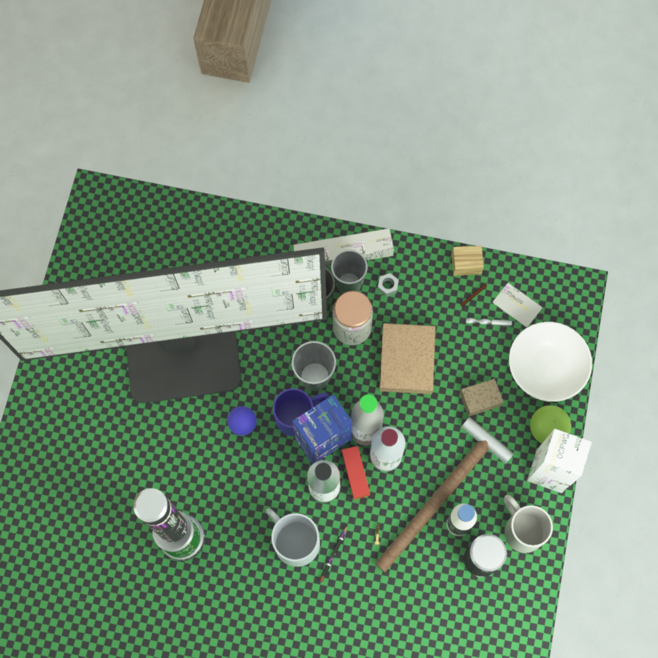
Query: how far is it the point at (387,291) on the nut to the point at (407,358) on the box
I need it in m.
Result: 0.15 metres
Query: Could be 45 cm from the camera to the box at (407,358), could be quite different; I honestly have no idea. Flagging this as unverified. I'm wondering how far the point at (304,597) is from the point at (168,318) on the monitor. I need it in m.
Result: 0.59 metres
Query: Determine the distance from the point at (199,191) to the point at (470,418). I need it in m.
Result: 1.39 metres
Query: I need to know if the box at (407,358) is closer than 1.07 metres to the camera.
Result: No
